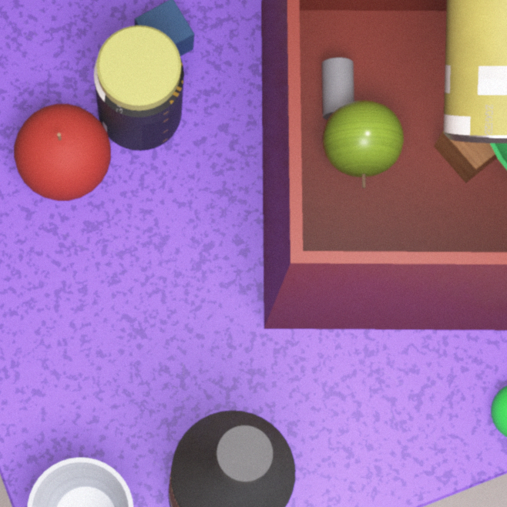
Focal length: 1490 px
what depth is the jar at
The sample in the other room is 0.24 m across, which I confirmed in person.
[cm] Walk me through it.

Real span ≈ 6.2 cm
Opposite edges: (95, 88), (182, 88)
Span in pixels = 182 - 95 = 87 px
Depth = focal length · real span / span in pixels = 1490 · 6.2 / 87 = 106.2 cm
